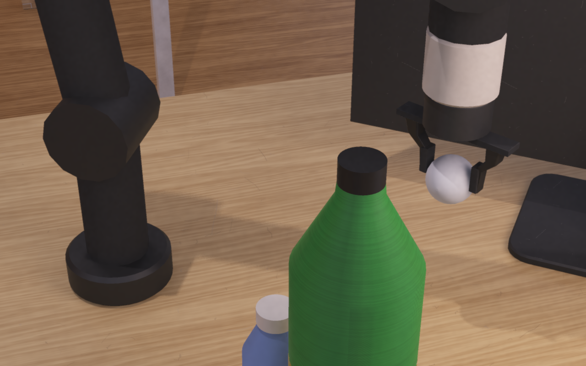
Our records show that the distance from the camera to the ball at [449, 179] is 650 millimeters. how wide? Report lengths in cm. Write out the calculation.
Depth = 65.0 cm (given)
Edge pixels: (425, 178), (469, 179)
Span in the image = √((469 − 425)² + (179 − 178)²) = 44 px
Focal length ≈ 990 px
True span = depth × span in the image ÷ focal length = 65.0 × 44 ÷ 990 = 2.9 cm
